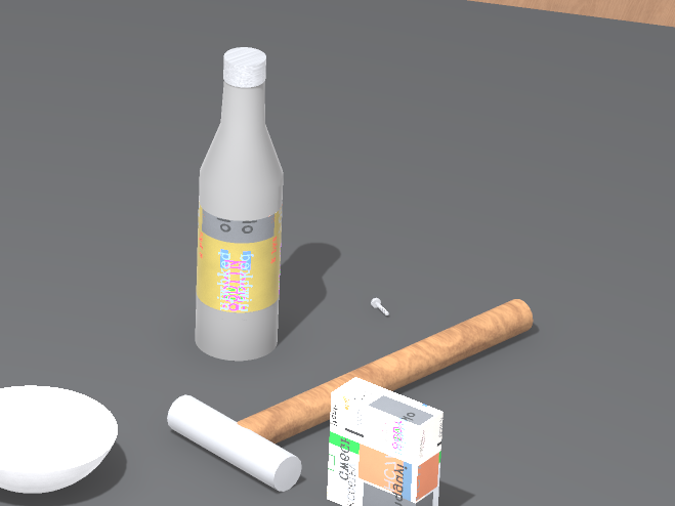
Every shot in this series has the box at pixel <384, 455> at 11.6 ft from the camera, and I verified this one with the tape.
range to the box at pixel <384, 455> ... 11.6 ft
